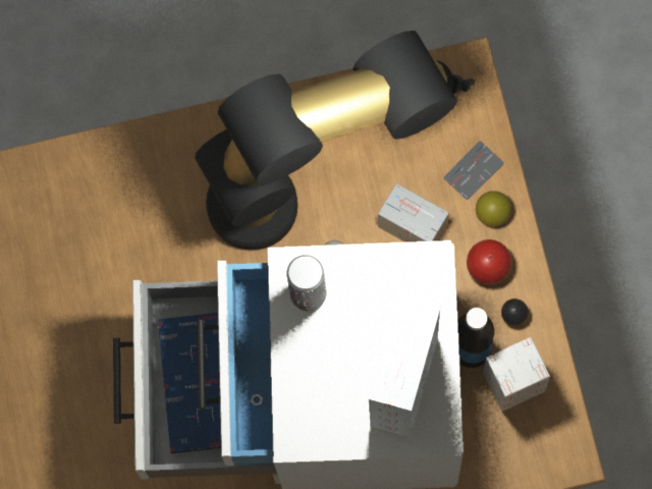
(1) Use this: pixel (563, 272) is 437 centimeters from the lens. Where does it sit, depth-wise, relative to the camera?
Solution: 437 centimeters.
